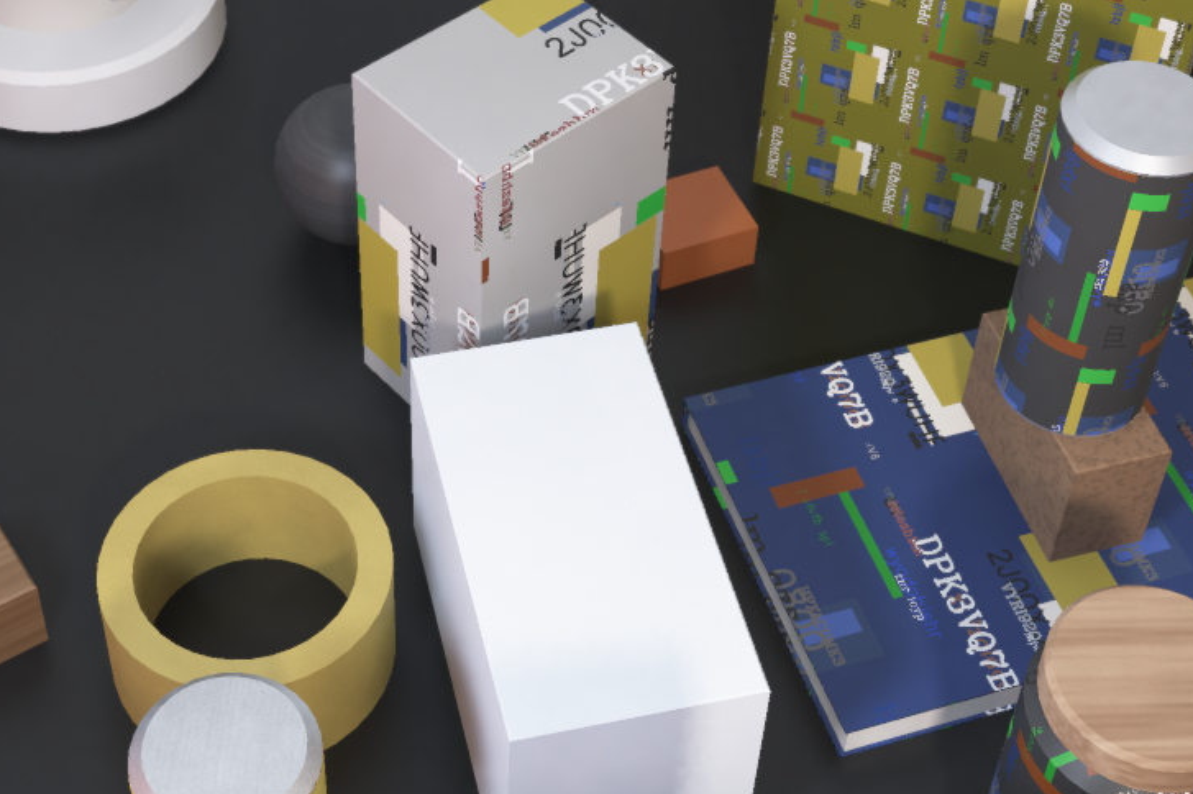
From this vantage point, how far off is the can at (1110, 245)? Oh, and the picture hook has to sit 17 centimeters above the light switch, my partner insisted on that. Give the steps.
Real size ≈ 5.1 cm
Opposite edges: (1030, 226), (1186, 271)
Apparent size = √((1186 − 1030)² + (271 − 226)²) = 162 px
Focal length ≈ 2230 px
Distance = focal length × real size / apparent size = 2230 × 5.1 / 162 = 70.2 cm
